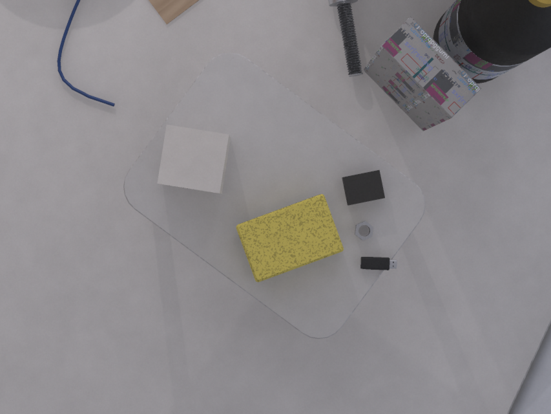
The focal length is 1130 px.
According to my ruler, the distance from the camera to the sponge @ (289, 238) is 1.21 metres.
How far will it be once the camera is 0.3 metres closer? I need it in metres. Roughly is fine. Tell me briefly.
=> That comes to 0.91 metres.
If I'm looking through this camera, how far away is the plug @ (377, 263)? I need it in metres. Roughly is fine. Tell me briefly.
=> Depth: 1.24 metres.
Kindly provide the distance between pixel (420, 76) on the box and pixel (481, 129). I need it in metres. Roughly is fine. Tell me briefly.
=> It comes to 0.24 metres.
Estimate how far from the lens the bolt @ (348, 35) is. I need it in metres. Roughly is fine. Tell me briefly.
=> The camera is 1.37 metres from the bolt @ (348, 35).
